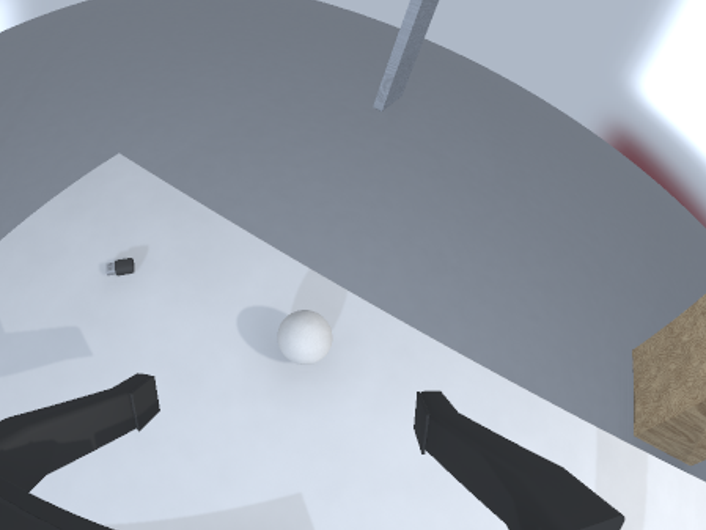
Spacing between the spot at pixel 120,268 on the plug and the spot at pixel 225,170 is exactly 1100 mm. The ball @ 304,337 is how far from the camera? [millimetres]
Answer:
about 247 mm
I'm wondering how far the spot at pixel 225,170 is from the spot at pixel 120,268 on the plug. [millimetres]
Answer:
1100 mm
